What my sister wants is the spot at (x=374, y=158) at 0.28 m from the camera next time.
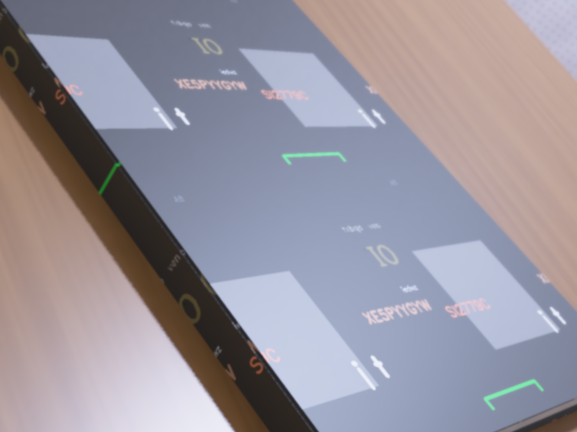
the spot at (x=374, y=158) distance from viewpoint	0.424 m.
